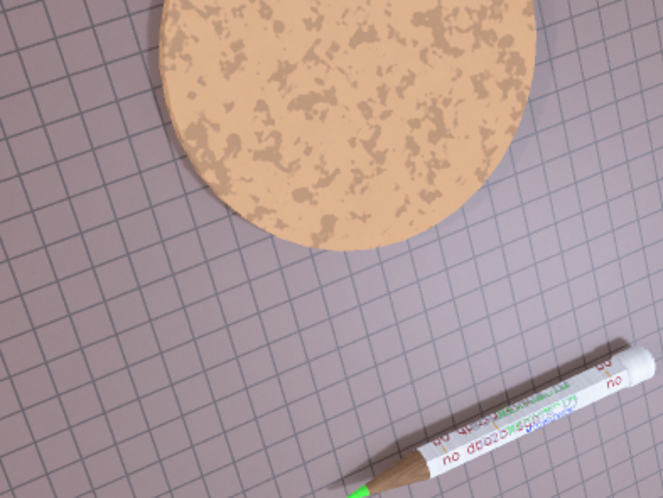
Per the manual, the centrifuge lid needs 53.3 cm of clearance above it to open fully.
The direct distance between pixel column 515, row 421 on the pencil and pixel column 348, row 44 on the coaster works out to 10.9 cm.
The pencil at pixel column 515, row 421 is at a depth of 32.1 cm.
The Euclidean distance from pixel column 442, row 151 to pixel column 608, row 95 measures 5.3 cm.
